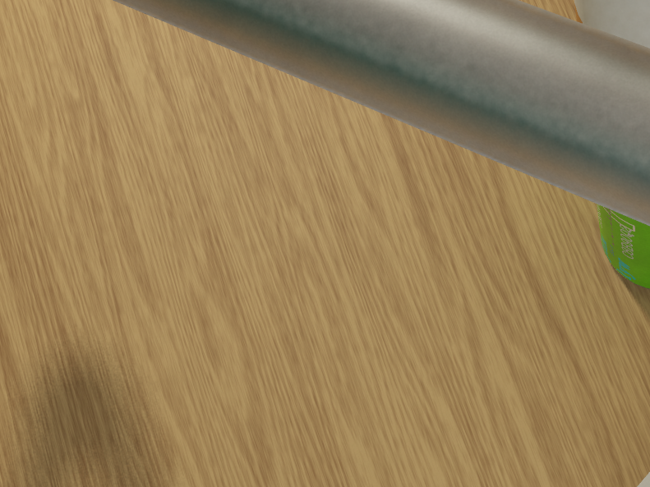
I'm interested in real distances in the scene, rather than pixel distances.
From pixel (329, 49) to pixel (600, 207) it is 487 mm.
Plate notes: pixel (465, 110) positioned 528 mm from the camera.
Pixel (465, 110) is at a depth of 528 mm.
